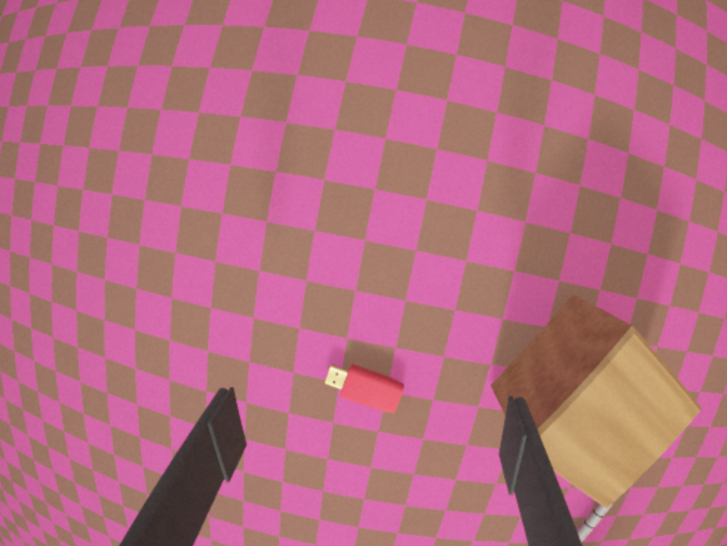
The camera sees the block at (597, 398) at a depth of 4 inches.
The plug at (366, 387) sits 5.9 inches from the camera.
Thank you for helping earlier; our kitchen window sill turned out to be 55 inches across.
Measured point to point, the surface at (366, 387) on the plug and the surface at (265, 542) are 4.3 inches apart.
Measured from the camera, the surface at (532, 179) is 5.5 inches away.
